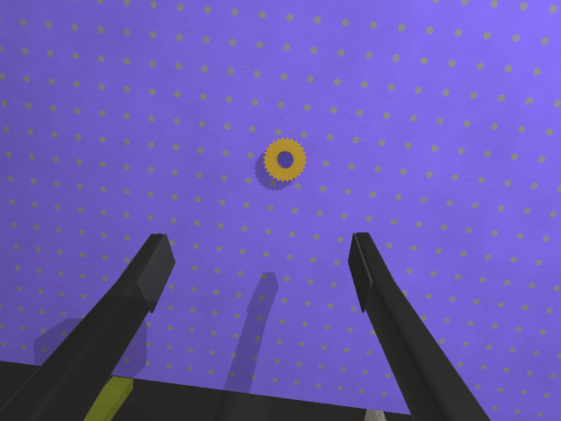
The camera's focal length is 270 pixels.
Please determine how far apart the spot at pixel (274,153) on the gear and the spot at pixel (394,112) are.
Approximately 93 mm.
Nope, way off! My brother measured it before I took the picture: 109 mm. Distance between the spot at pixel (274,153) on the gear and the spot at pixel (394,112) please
109 mm.
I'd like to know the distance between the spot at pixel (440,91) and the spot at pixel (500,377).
Approximately 283 mm.
